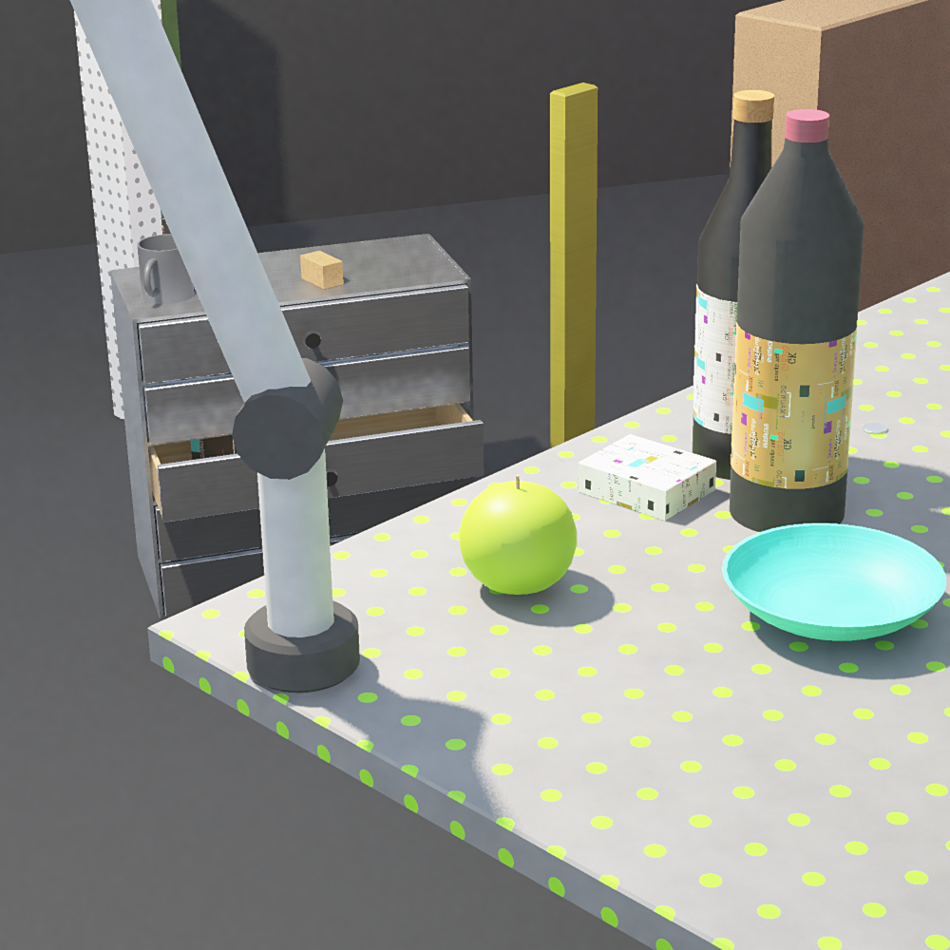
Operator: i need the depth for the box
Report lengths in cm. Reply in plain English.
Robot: Roughly 158 centimeters from the viewpoint.
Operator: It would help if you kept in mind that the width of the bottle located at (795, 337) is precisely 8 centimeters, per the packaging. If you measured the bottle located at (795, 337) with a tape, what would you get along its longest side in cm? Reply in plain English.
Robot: 29 centimeters end to end.
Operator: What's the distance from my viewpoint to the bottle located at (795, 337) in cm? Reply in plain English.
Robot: It's 138 centimeters away.
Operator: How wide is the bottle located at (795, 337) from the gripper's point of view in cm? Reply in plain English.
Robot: 8 centimeters wide.
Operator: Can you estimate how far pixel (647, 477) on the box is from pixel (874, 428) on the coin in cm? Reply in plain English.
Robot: I get 23 centimeters.
